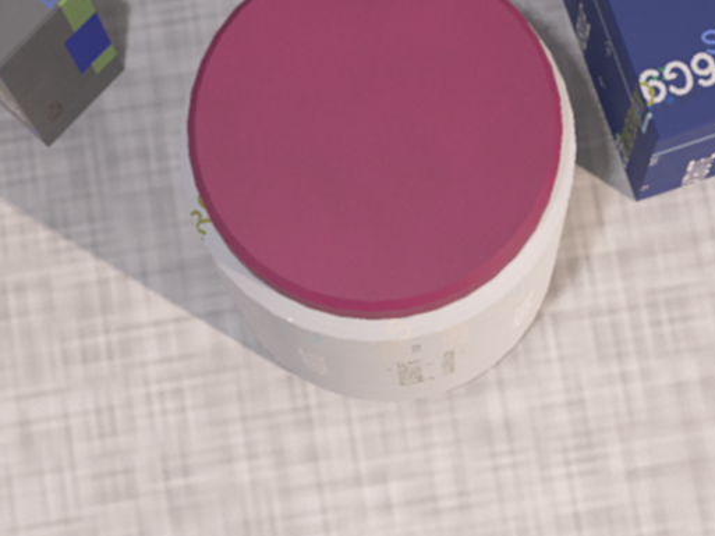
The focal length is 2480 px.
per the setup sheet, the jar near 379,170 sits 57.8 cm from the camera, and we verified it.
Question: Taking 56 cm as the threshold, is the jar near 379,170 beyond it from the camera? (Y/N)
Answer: Y

